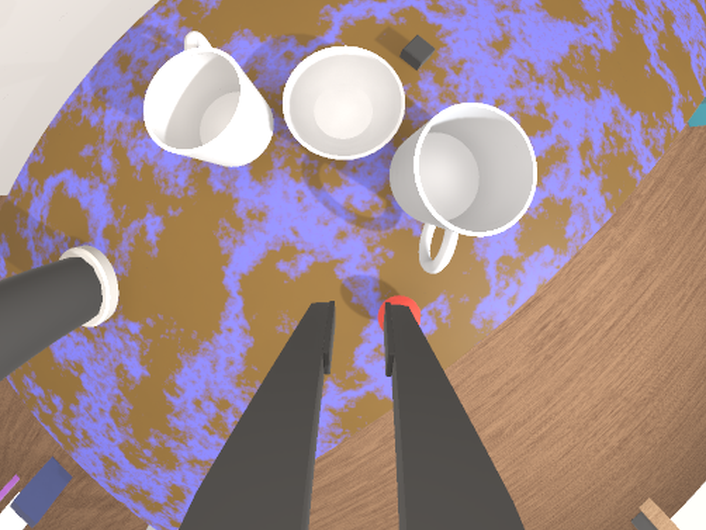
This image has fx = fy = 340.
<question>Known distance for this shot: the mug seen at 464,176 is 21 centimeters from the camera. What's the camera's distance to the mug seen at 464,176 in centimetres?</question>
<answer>21 centimeters</answer>
